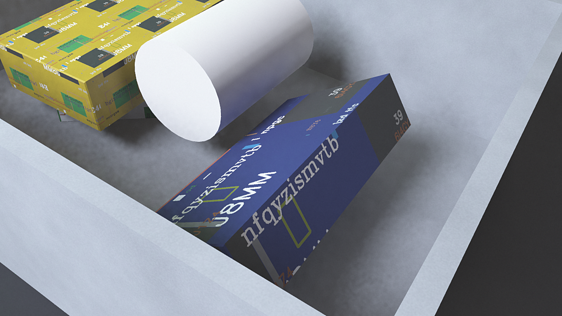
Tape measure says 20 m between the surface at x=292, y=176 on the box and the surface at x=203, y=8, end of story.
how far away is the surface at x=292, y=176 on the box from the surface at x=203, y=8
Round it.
About 20 centimetres, going by the photo. Is 20 m a typo?

